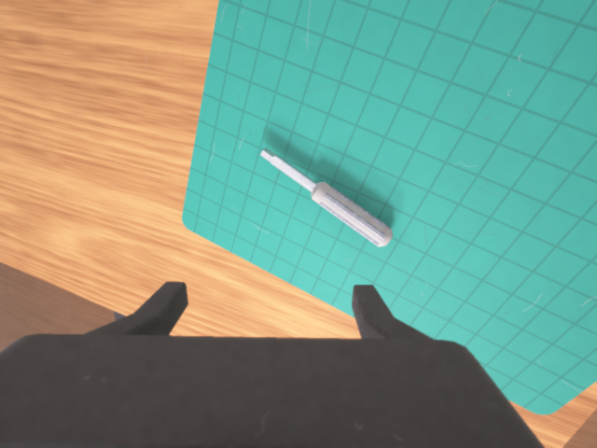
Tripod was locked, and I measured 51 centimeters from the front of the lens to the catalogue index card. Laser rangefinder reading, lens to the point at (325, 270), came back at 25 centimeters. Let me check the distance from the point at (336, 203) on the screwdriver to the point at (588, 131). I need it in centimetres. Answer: 14.8 centimeters
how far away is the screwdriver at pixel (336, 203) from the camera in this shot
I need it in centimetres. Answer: 20.8 centimeters
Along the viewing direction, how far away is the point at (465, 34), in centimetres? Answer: 16.5 centimeters
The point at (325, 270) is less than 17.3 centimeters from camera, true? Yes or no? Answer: No
